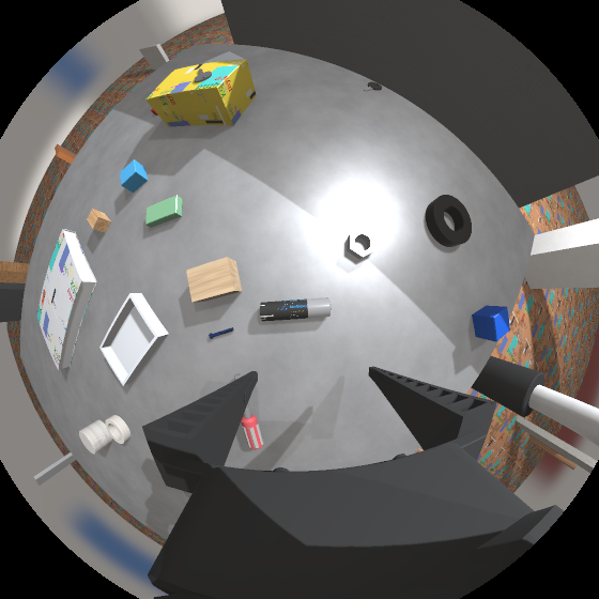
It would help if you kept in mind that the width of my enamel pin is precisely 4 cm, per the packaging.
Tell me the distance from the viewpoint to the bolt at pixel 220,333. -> 20.7 cm.
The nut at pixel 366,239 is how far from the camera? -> 20 cm.
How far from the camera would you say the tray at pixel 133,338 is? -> 21.2 cm.
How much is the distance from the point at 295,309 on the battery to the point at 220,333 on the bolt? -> 8.4 cm.
